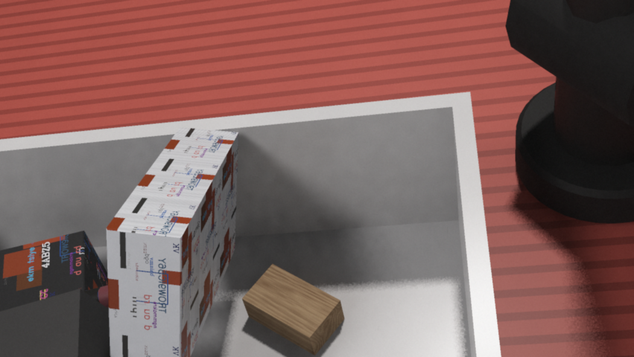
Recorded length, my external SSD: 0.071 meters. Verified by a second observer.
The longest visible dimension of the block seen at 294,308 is 0.065 meters.
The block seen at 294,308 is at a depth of 0.633 meters.
